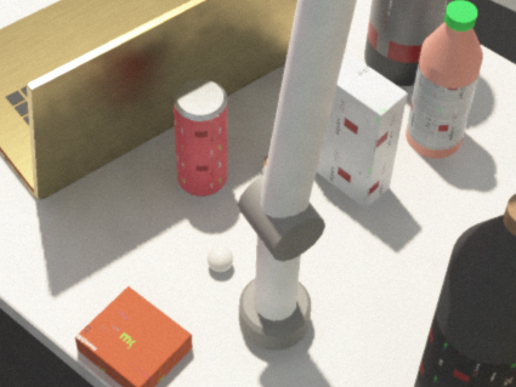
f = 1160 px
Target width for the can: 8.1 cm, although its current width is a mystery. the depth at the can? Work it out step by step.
Actual span ≈ 5.0 cm
Endpoints: (175, 137), (226, 137)
Span in pixels = 226 - 175 = 51 px
Depth = focal length * actual span / span in pixels = 1160 * 5.0 / 51 = 113.7 cm
